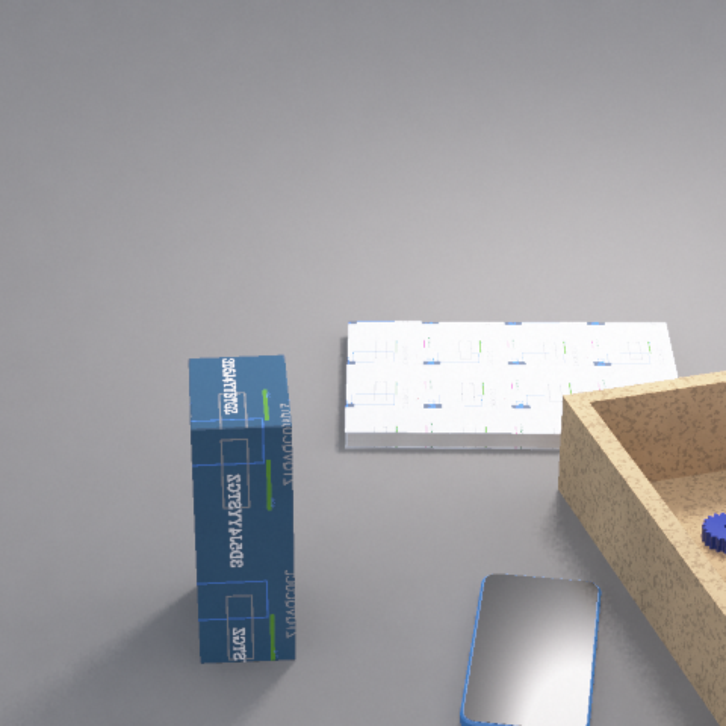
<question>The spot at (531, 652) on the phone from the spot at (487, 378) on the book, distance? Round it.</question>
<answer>Approximately 0.3 metres</answer>
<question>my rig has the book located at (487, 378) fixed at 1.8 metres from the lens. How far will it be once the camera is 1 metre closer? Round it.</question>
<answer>0.8 metres</answer>
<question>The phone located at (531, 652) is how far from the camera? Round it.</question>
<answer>Approximately 1.5 metres</answer>
